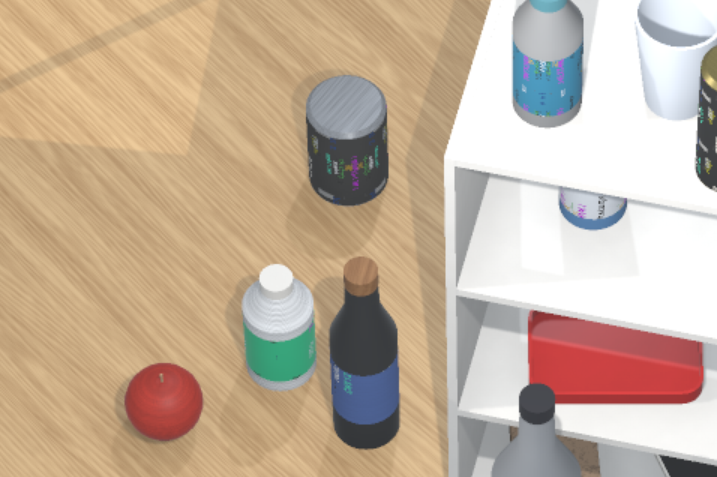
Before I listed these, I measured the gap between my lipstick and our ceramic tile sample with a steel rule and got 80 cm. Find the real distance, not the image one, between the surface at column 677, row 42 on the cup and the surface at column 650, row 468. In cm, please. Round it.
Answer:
roughly 56 cm
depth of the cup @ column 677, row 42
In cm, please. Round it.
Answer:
That's 382 cm.
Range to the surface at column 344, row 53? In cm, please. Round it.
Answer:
455 cm or so.
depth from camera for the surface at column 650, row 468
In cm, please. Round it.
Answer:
The surface at column 650, row 468 sits about 425 cm away.
